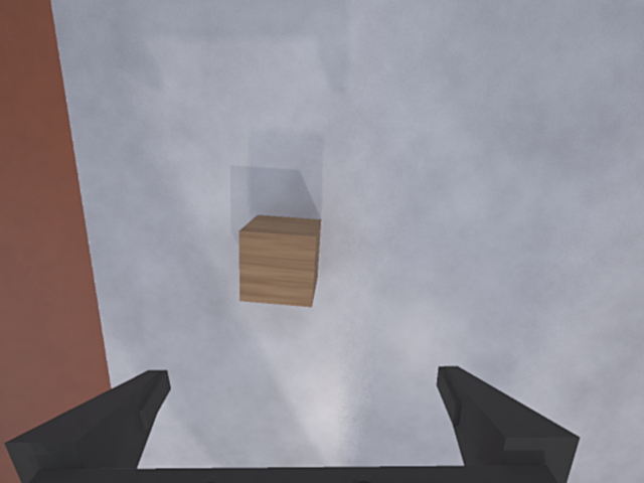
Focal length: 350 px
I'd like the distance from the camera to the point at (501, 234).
26 cm

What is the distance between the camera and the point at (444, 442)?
31 cm

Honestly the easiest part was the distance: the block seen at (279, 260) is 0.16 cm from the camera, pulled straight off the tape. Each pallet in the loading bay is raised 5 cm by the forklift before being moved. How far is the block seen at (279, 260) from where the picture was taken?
About 22 cm, going by the photo. Is 0.16 cm a typo?

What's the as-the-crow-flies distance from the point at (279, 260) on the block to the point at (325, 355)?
11 cm

